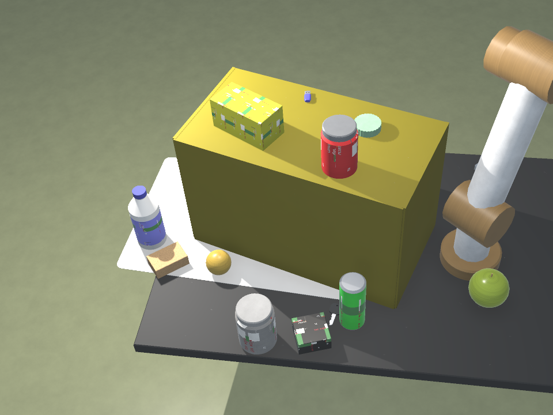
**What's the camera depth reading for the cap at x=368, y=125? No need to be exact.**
5ft.

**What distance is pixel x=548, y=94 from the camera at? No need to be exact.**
4ft.

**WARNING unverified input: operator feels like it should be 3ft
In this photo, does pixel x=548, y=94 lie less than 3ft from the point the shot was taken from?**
No.

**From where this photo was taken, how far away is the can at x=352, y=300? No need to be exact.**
5ft.

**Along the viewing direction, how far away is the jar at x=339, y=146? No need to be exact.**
4ft.

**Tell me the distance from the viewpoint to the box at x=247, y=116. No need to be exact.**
5ft.

